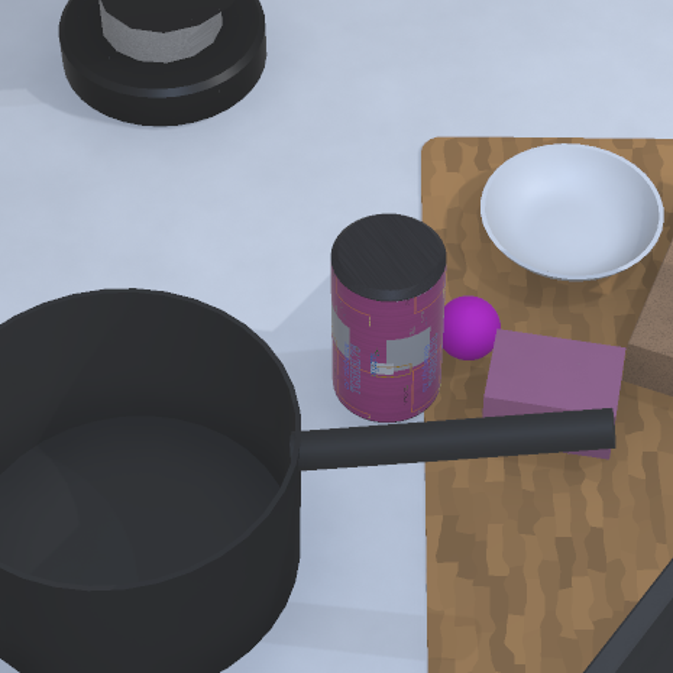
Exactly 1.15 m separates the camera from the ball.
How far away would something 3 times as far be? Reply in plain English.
That would be 3.45 m.

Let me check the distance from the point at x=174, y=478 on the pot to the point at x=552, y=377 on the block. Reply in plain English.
I get 0.2 m.

